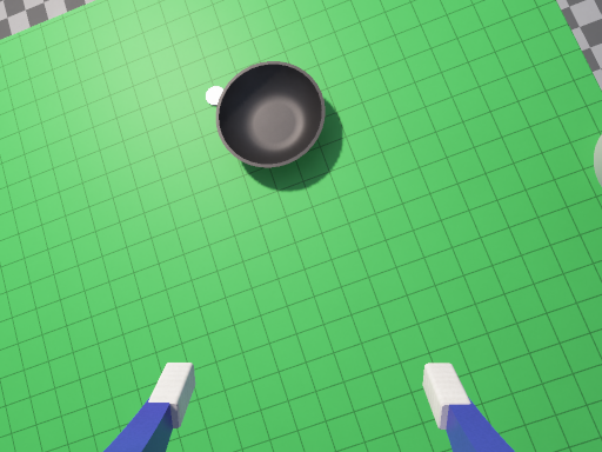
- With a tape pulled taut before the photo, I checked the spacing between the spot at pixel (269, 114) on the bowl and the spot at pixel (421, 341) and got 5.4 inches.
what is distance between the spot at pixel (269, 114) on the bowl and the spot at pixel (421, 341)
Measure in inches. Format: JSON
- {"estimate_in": 5.4}
